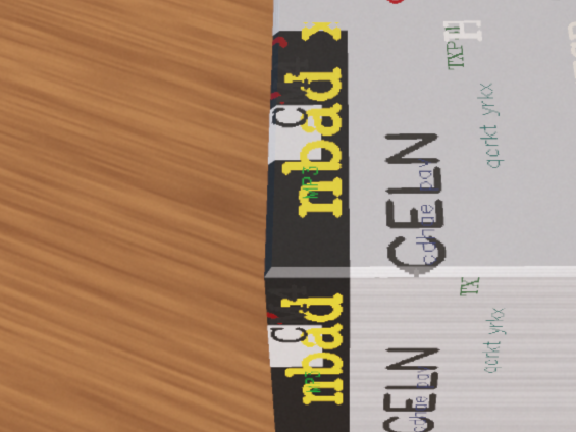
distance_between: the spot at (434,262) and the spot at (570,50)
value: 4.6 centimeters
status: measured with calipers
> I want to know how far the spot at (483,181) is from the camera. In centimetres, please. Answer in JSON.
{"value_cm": 21.4}
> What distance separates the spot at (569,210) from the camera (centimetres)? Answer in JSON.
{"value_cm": 21.1}
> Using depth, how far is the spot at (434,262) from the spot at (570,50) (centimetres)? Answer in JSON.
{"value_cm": 4.6}
